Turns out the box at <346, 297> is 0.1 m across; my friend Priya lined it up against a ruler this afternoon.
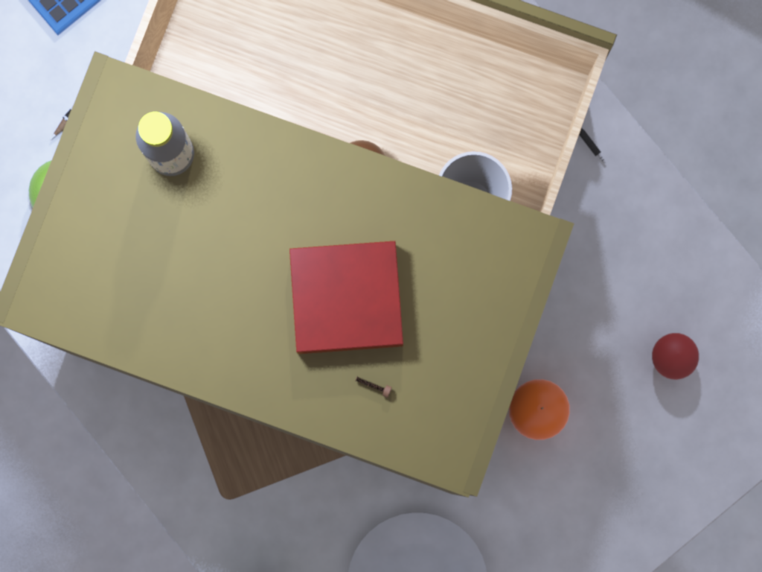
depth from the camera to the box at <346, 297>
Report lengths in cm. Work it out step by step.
Physical size = 10.0 cm (as stated)
Opposite edges: (293, 301), (399, 293)
Size in the image = √((399 - 293)² + (301 - 293)²) = 106 px
Focal length ≈ 1700 px
Depth = focal length × physical size / size in the image = 1700 × 10.0 / 106 = 160.4 cm
